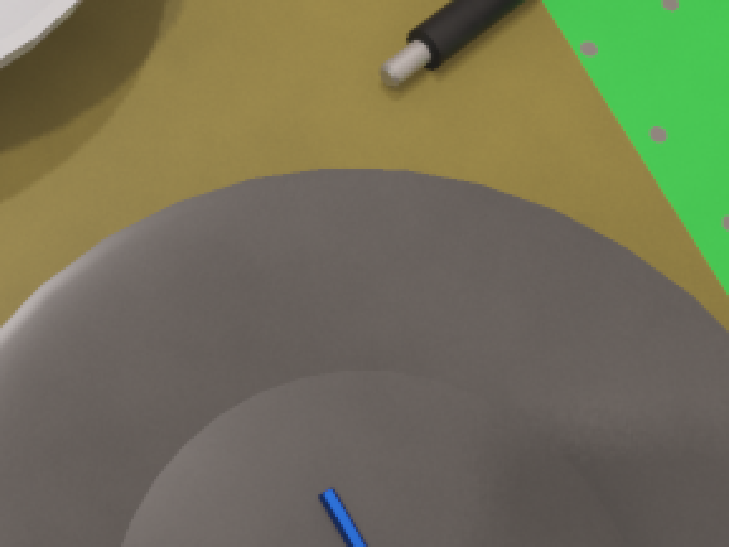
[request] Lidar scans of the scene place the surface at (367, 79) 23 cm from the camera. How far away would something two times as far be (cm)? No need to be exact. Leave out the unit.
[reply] 46
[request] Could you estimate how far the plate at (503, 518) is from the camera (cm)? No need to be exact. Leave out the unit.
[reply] 20
